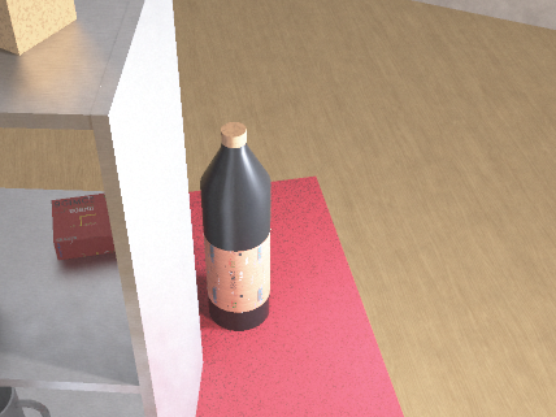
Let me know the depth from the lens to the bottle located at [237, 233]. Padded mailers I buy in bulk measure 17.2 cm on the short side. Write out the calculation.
Real span: about 8.4 cm
Edges: (203, 226), (269, 226)
Span in pixels = 269 - 203 = 66 px
Focal length: about 830 px
Depth = focal length * real span / span in pixels = 830 * 8.4 / 66 = 105.6 cm
